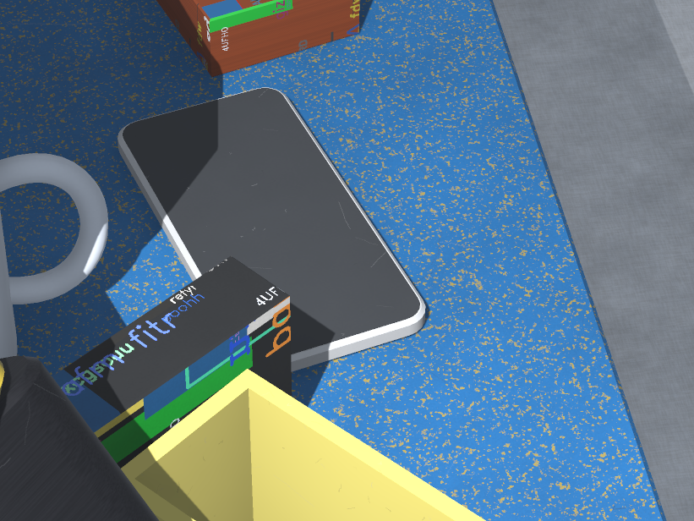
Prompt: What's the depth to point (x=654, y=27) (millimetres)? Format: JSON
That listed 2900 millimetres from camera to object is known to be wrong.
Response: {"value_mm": 2373}

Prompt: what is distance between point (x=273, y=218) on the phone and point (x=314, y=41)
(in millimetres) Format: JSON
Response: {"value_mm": 116}

